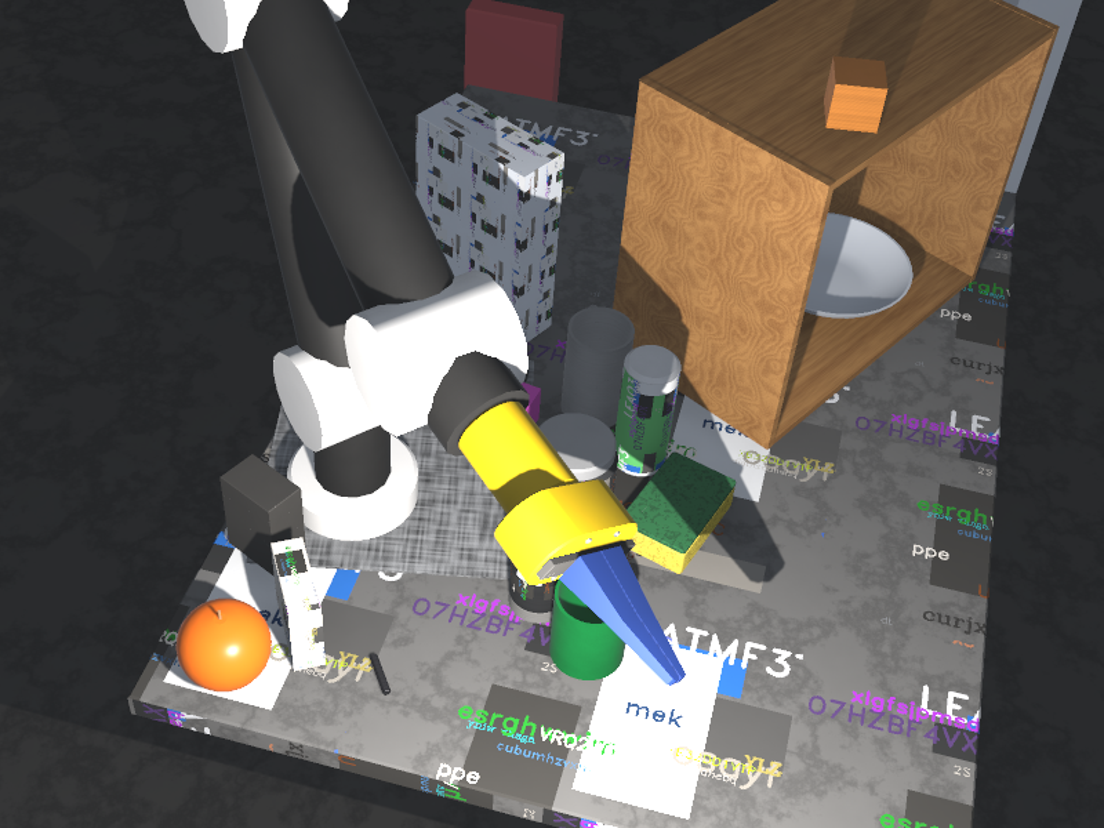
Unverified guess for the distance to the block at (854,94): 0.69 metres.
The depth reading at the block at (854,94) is 1.33 metres.
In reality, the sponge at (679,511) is 0.07 metres wide.
